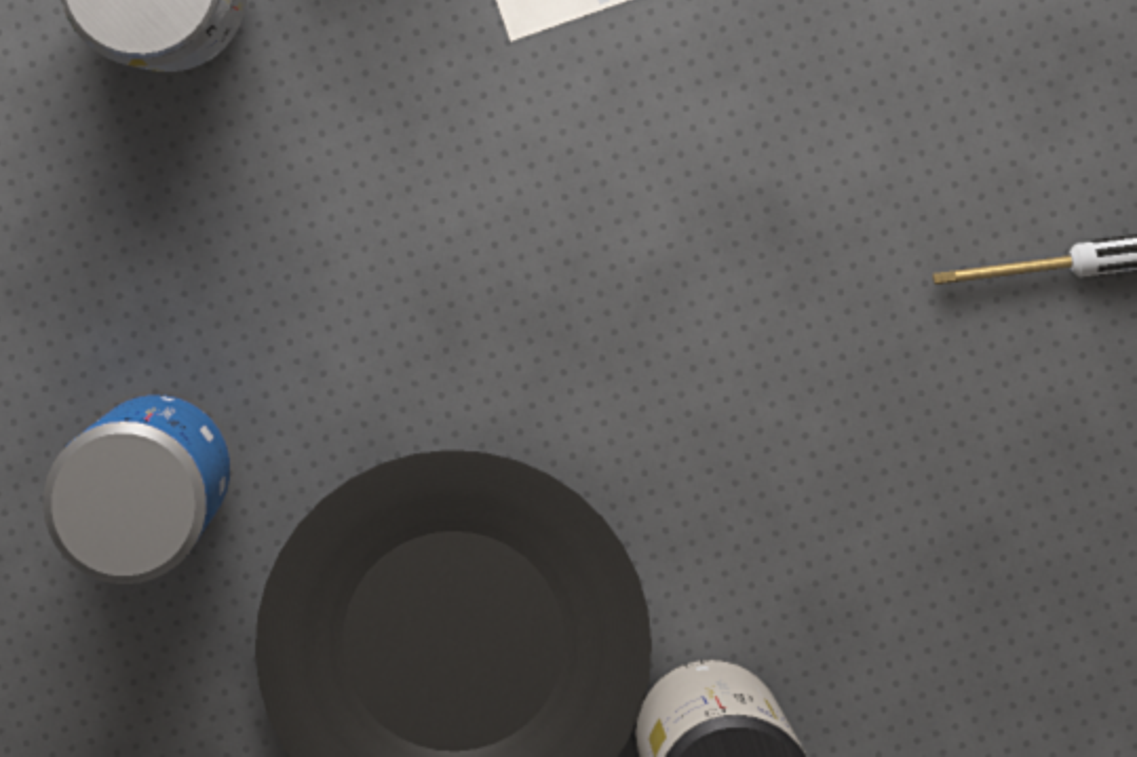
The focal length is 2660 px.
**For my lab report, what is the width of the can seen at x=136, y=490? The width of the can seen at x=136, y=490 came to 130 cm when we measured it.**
That 130 cm doesn't fit this picture. I'd estimate 6.3 cm.

